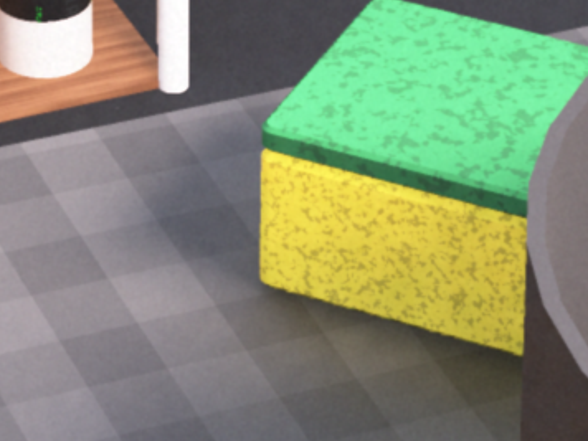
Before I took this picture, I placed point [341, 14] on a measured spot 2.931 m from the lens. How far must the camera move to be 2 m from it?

0.931 m

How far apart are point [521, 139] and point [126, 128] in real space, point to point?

Approx. 0.137 m

